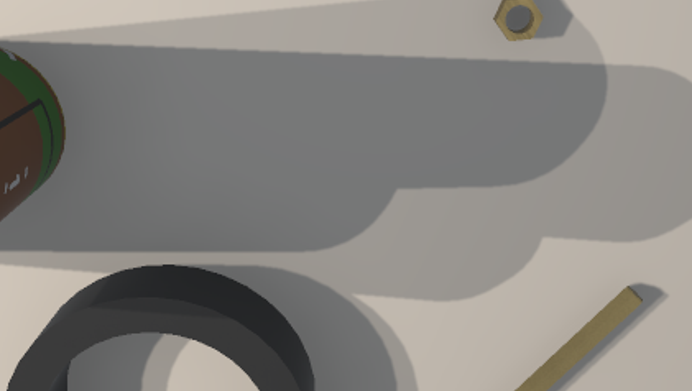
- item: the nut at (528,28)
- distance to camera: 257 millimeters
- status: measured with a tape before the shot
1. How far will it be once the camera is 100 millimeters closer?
157 millimeters
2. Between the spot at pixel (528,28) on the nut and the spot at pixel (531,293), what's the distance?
about 94 millimeters
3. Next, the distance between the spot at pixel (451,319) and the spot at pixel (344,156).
about 71 millimeters
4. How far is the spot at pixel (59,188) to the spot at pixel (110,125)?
about 29 millimeters
